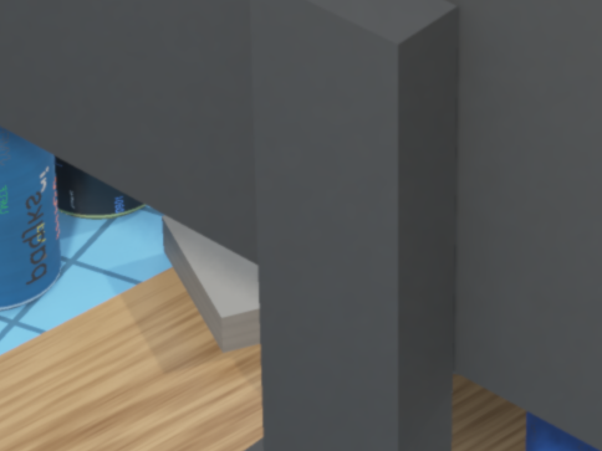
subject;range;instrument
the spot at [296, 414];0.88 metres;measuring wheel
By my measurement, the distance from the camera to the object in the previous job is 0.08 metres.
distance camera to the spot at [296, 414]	0.88 metres
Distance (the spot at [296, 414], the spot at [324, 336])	0.03 metres
